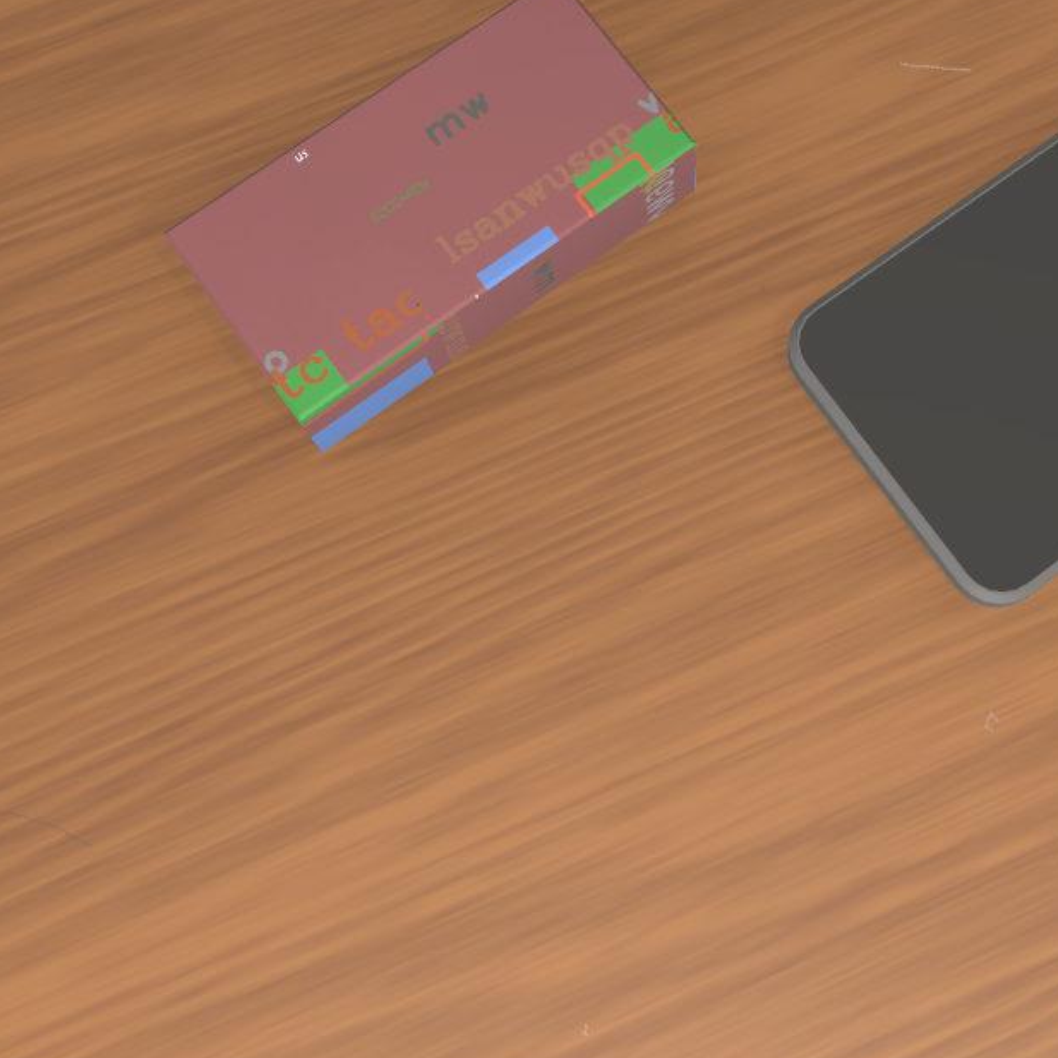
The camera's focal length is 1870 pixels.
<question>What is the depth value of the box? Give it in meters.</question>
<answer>0.357m</answer>
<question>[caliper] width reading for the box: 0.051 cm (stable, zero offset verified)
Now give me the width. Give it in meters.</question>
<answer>0.051 cm can't be right. It looks like about 0.051m.</answer>
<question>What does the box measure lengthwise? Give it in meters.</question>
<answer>0.092m</answer>
